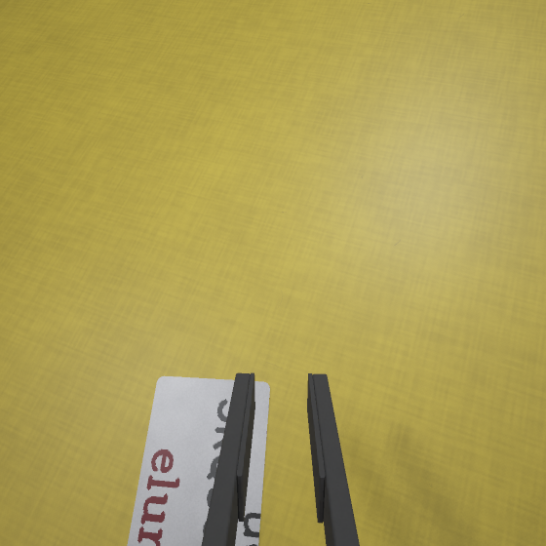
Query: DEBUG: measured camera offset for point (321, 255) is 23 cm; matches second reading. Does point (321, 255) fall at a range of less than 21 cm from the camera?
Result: no
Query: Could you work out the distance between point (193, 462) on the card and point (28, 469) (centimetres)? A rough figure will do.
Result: 8
